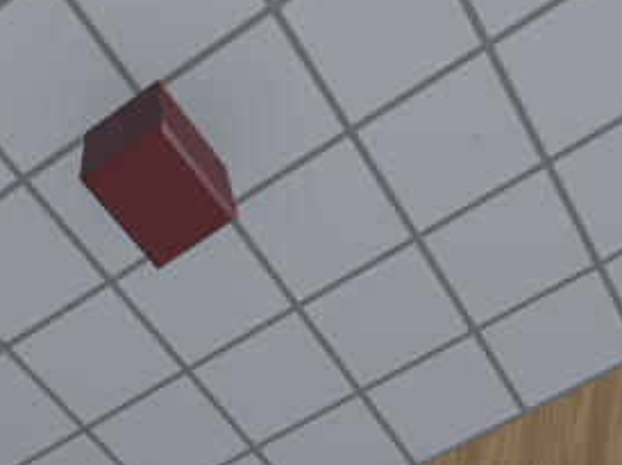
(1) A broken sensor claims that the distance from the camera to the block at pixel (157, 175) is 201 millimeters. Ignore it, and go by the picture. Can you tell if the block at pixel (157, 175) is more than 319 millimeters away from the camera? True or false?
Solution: False.
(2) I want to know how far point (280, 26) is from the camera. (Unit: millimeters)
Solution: 233
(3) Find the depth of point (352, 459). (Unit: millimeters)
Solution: 312
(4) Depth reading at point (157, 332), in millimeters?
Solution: 271
